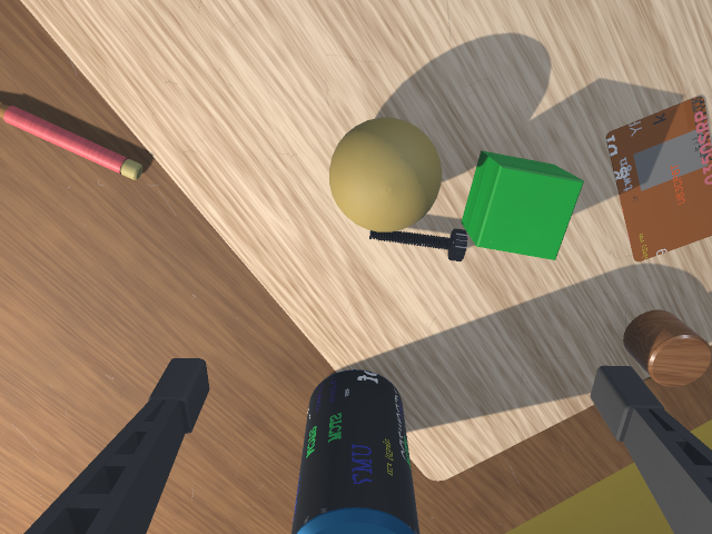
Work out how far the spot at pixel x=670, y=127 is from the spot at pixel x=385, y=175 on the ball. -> 17.3 centimetres
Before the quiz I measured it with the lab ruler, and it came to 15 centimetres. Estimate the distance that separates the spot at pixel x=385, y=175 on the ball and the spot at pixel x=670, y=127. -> 15 centimetres
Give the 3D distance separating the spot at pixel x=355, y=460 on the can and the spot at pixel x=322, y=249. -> 10.7 centimetres
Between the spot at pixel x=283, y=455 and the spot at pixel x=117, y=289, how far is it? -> 14.6 centimetres
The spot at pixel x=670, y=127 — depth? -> 24.5 centimetres
